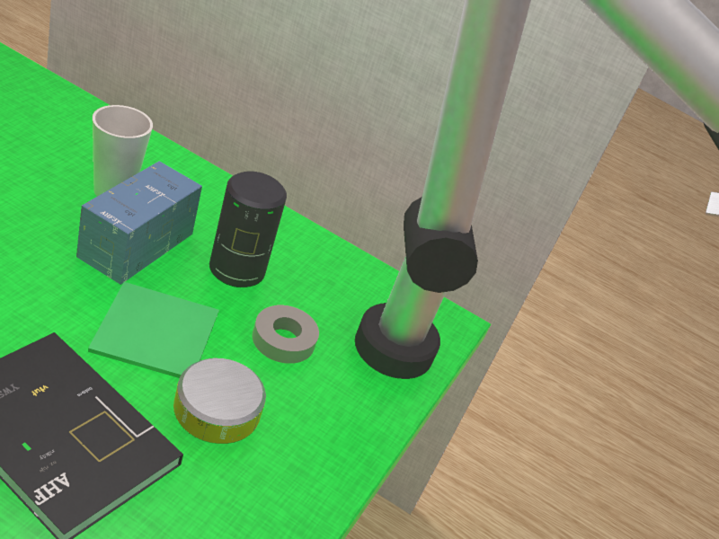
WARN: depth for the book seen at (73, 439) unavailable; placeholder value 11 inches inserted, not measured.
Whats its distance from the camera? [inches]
30.7

